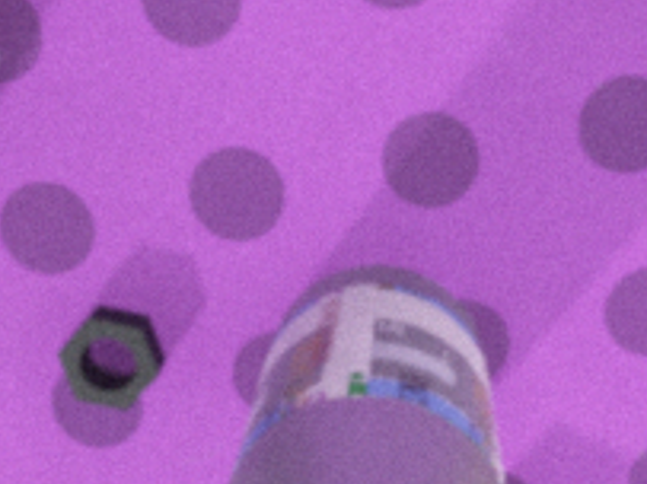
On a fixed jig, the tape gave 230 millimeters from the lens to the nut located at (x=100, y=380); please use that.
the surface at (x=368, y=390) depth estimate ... 168 millimeters
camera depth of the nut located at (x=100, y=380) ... 230 millimeters
